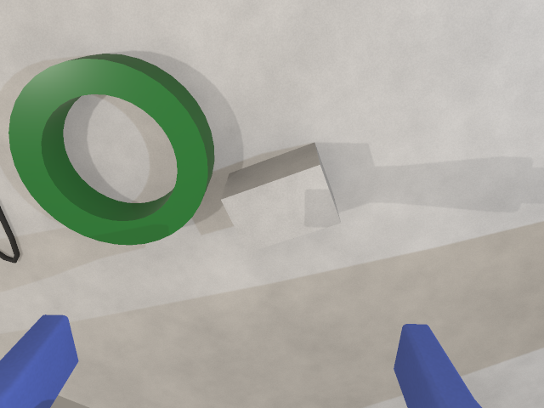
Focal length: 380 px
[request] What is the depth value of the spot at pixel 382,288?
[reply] Roughly 11.1 in from the viewpoint.
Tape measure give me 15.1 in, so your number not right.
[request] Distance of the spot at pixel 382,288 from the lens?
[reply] 15.1 in from the camera.
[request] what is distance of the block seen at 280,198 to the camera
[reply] Depth: 11.1 in.
